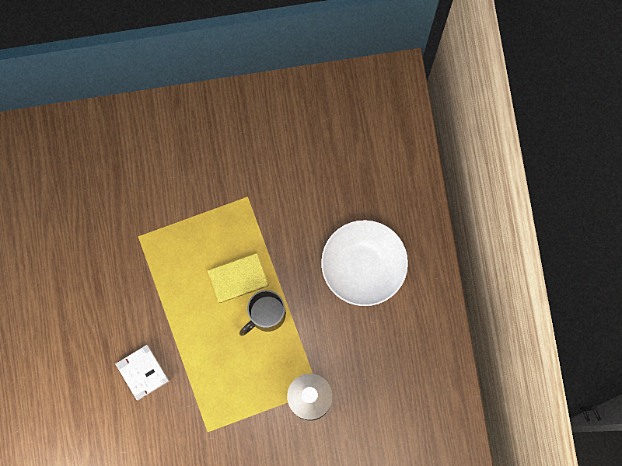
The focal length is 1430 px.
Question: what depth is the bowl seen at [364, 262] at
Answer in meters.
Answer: 3.04m

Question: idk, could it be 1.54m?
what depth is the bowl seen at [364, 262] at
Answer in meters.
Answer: 3.04m

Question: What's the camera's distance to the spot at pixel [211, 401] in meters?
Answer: 3m

